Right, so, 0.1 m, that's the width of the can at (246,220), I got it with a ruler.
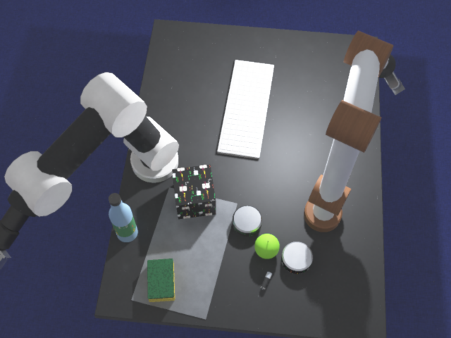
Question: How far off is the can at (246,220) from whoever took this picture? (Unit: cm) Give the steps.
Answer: Real size ≈ 10.0 cm (as stated)
Endpoints: (232, 221), (261, 221)
Size in pixels = 261 − 232 = 29 px
Focal length ≈ 590 px
Depth = focal length × real size ÷ size in pixels = 590 × 10.0 ÷ 29 = 203.4 cm
